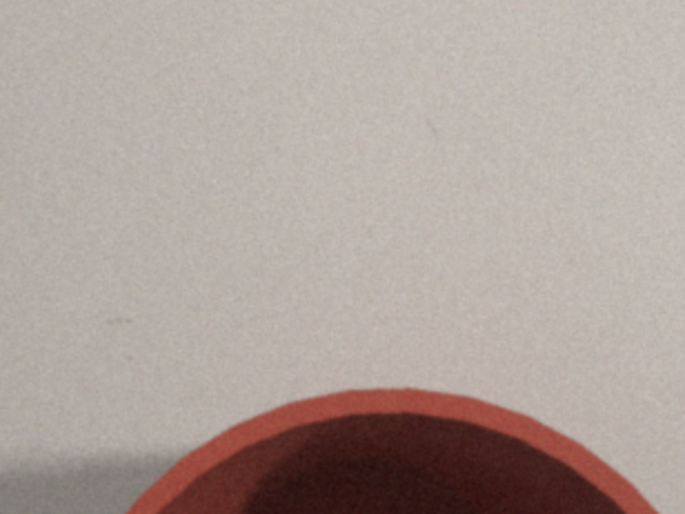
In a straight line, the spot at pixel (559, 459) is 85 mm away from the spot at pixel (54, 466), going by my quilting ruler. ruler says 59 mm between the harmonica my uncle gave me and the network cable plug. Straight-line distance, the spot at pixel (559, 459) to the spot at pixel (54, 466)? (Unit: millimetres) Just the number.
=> 85
